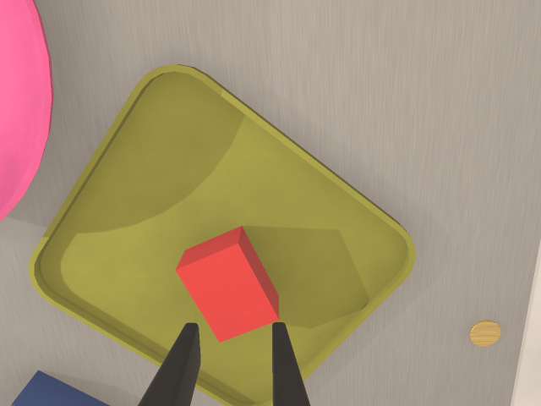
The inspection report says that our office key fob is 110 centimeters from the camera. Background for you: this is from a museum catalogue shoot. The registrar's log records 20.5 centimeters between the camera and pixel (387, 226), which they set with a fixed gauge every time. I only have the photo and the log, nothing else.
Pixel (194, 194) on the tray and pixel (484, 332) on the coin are 18.4 centimeters apart.
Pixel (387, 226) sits 20.5 centimeters from the camera.
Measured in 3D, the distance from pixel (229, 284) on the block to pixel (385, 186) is 9.3 centimeters.
